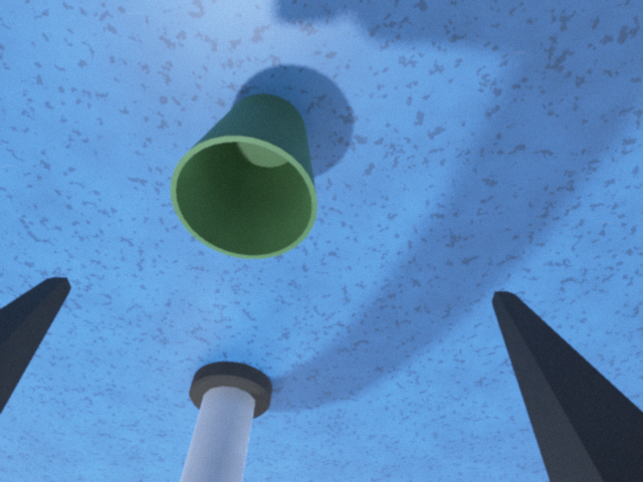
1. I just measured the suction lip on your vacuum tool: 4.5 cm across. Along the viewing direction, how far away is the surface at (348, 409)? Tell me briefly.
Approximately 51.7 cm.
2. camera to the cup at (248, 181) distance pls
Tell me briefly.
Close to 29.8 cm.
